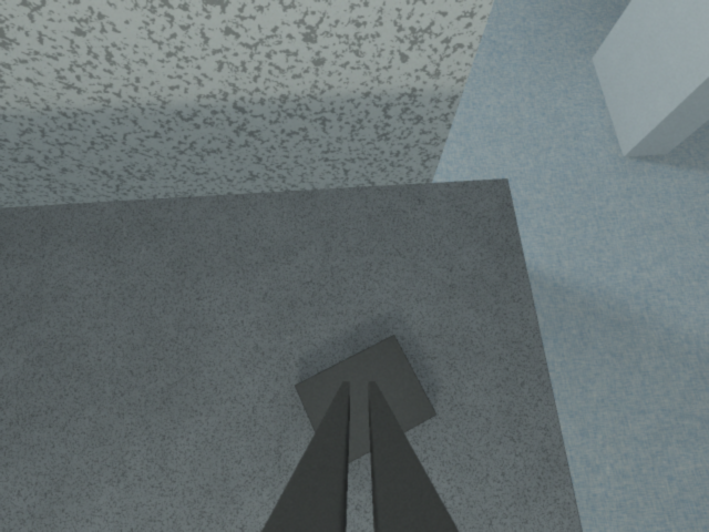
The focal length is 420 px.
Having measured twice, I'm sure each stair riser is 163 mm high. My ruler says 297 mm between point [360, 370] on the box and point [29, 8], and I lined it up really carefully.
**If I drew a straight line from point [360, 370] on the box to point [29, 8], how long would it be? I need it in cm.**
Going straight from point [360, 370] on the box to point [29, 8] covers 29.7 cm.

